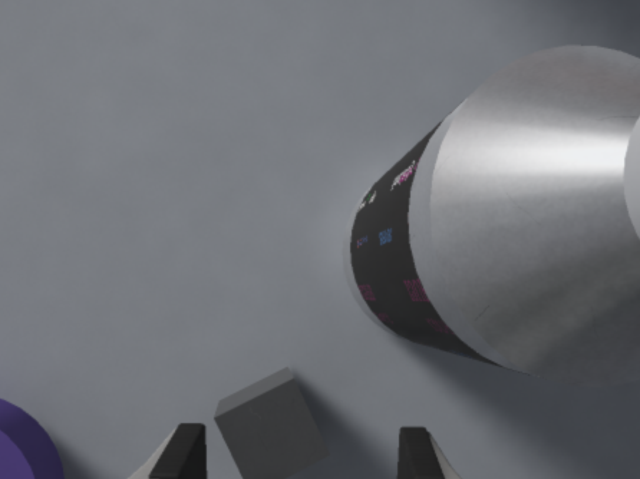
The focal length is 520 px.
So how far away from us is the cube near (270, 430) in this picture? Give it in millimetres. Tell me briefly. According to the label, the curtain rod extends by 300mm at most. The camera is 145mm from the cube near (270, 430).
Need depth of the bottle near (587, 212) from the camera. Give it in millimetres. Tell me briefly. I'd estimate 72mm.
